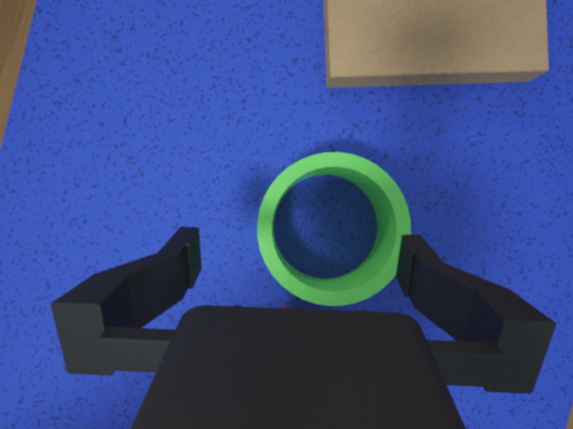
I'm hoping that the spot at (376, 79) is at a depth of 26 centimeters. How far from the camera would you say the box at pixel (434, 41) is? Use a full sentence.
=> The depth of the box at pixel (434, 41) is 26.2 centimeters.
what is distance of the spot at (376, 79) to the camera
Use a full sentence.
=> The spot at (376, 79) sits 27 centimeters from the camera.
